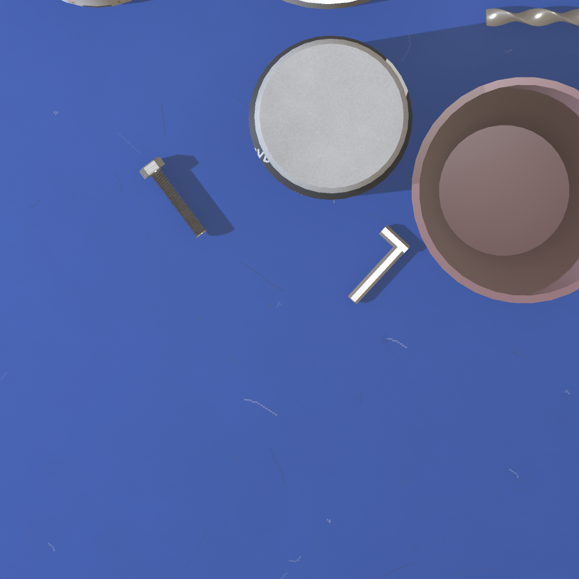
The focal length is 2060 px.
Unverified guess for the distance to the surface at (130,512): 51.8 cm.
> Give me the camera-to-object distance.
88.1 cm.
